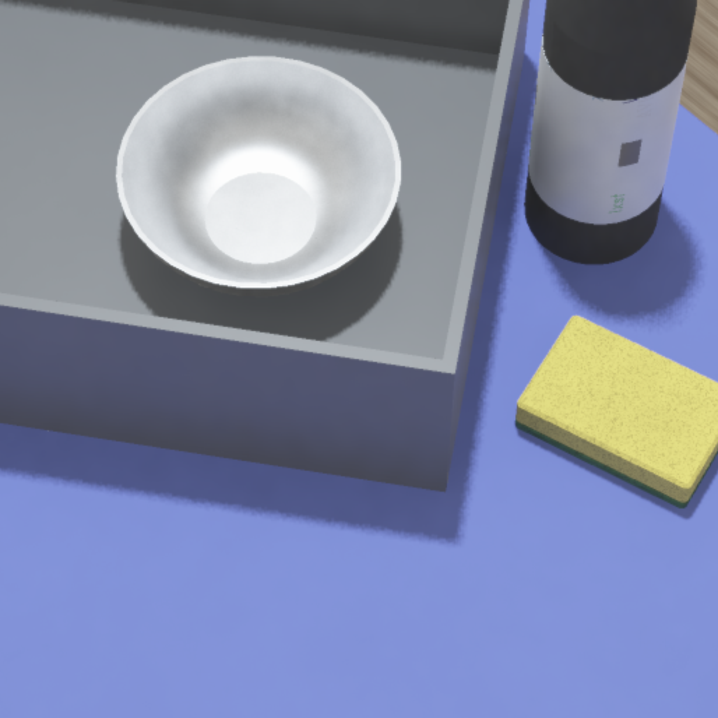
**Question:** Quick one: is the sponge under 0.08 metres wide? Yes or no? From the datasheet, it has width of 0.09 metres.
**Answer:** no

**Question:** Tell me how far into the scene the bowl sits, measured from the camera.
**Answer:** approx. 1.97 metres

